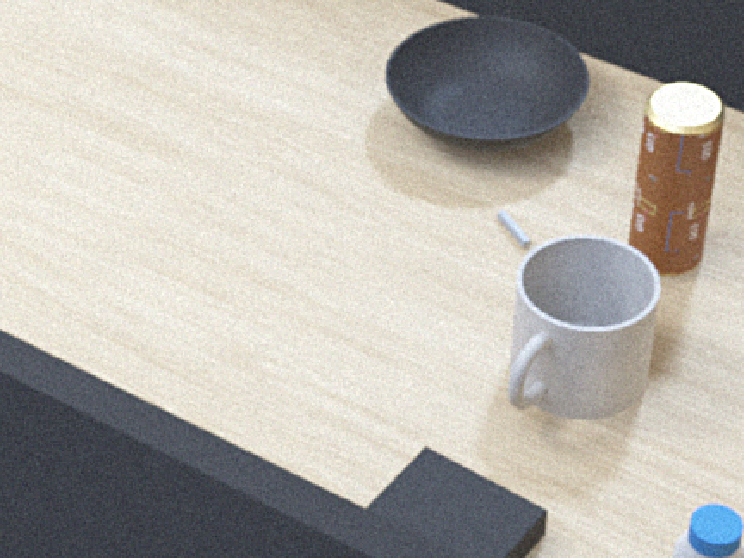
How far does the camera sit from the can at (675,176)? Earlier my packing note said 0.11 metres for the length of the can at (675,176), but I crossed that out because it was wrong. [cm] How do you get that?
Real span ≈ 13.7 cm
Edge pixels: (664, 275), (688, 85)
Apparent span = √((688 − 664)² + (275 − 85)²) = 192 px
Focal length ≈ 2080 px
Distance from the camera = focal length × real span / apparent span = 2080 × 13.7 / 192 = 148.4 cm
